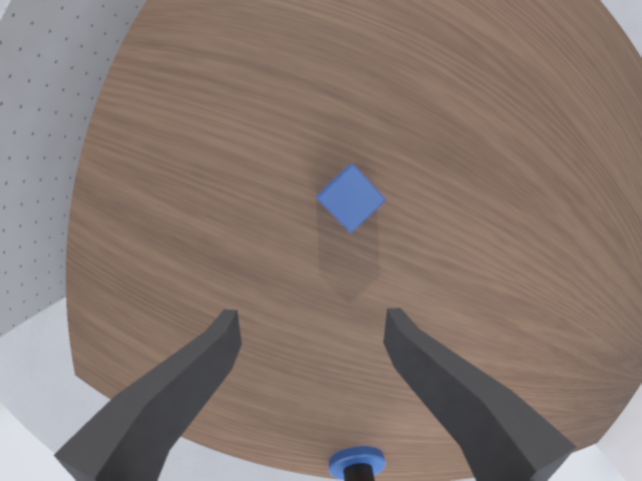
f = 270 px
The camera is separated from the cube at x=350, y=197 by 208 millimetres.
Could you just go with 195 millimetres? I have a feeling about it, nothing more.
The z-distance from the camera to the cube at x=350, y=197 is 208 millimetres.
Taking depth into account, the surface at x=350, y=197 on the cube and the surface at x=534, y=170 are 236 millimetres apart.
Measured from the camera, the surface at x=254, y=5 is 200 millimetres away.
